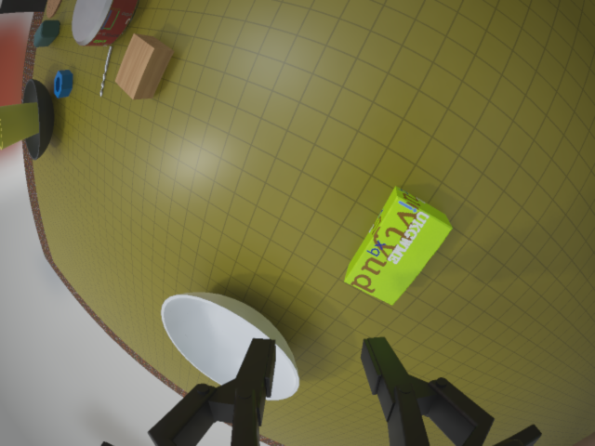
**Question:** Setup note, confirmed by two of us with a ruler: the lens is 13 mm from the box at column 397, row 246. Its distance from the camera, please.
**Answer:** 13 mm can't be right. It looks like about 13 centimeters.

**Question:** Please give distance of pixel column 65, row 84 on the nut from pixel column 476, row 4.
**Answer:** ~39.9 centimeters

